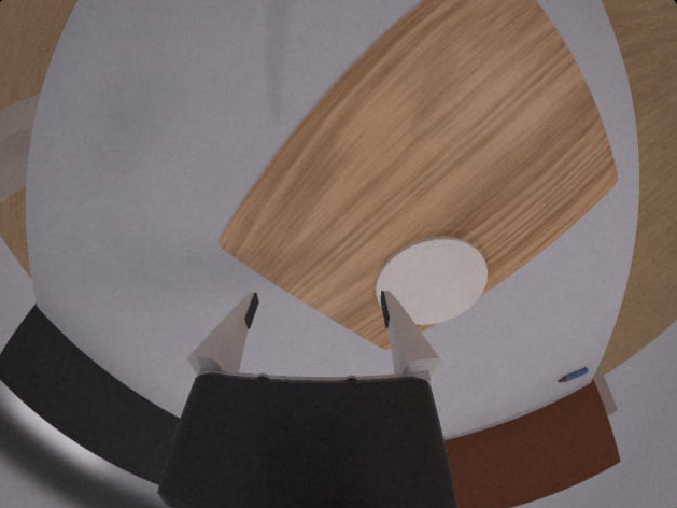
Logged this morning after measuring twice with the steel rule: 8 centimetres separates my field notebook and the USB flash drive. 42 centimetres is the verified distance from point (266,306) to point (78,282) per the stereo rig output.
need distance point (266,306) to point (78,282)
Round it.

42 centimetres

